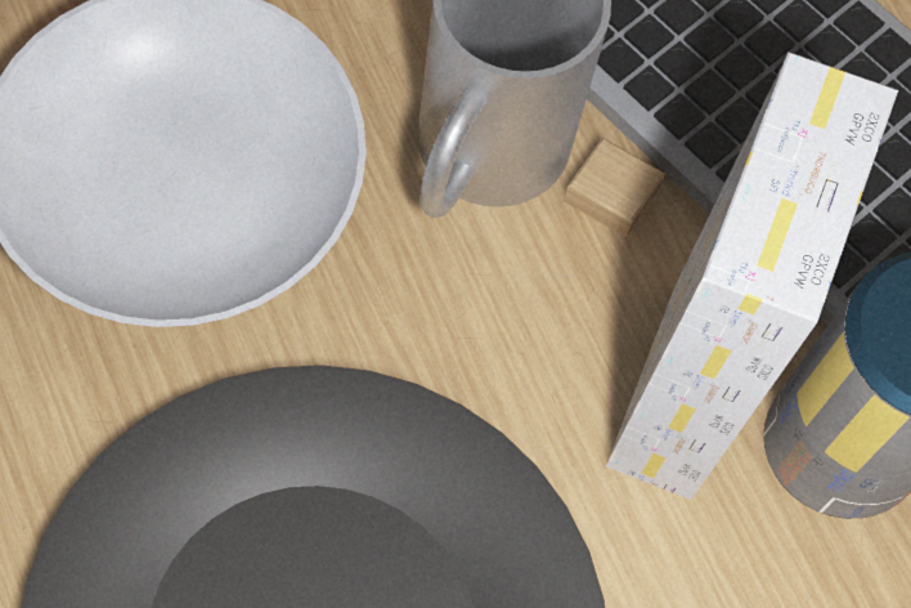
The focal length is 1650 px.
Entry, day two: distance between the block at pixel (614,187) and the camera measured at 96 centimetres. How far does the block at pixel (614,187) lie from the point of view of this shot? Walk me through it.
Distance ≈ 96.0 cm (from the question)
No estimate is needed, so the answer is 96.0 cm.
